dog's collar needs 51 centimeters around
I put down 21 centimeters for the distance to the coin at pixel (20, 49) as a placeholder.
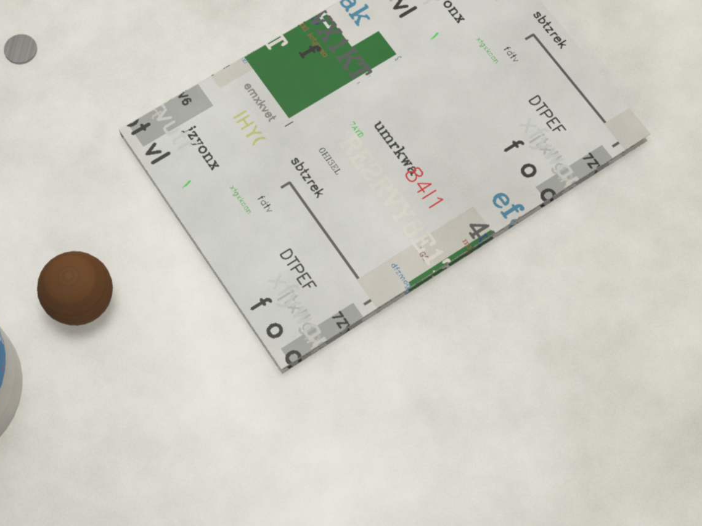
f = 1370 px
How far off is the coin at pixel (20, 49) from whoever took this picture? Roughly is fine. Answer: About 80 centimeters from the camera.
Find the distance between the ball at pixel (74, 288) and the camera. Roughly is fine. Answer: Somewhere near 71 centimeters.
